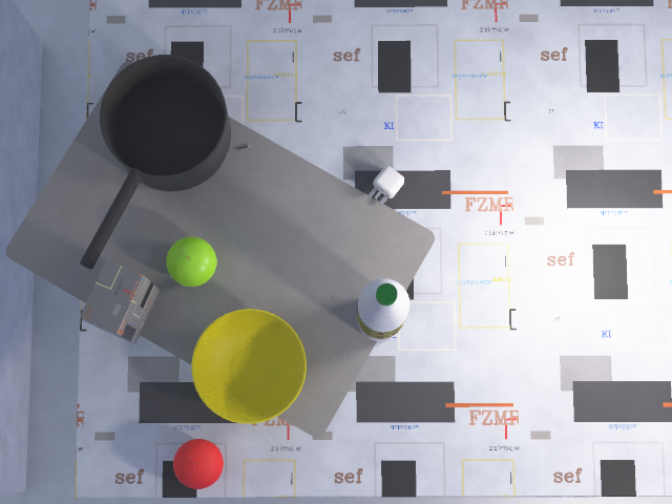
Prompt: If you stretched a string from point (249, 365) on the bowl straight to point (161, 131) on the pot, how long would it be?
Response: 0.42 m.

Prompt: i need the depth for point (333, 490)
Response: 1.98 m.

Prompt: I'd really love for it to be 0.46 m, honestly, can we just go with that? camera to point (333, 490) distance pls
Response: 1.98 m.

